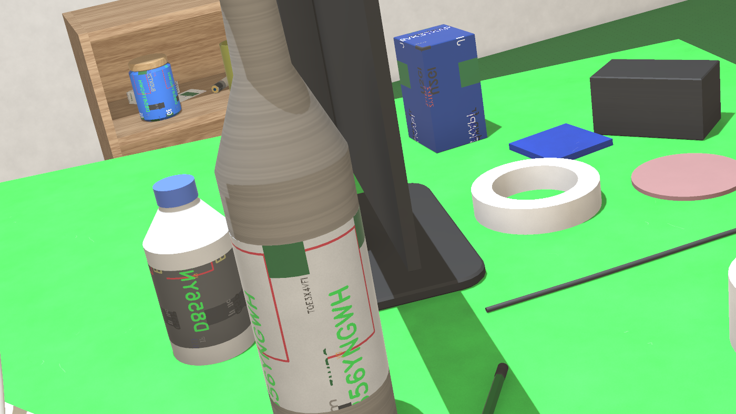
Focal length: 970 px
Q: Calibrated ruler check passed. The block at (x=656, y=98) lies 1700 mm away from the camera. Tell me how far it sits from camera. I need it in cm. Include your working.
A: Depth = 170.0 cm (as stated)
There's nothing to calculate: the depth is 170.0 cm.
